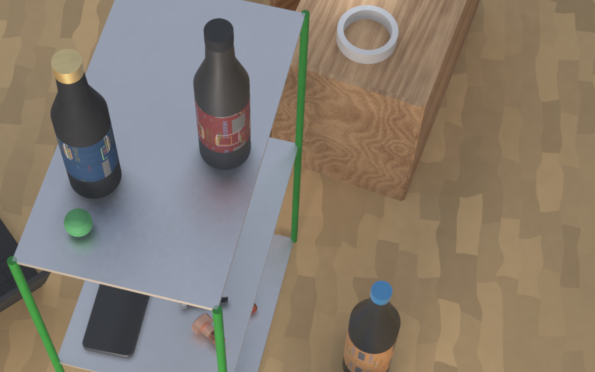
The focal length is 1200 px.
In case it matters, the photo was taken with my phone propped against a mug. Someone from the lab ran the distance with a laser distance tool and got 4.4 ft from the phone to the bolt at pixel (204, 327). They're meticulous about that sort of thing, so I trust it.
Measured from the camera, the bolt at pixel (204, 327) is 4.4 ft away.
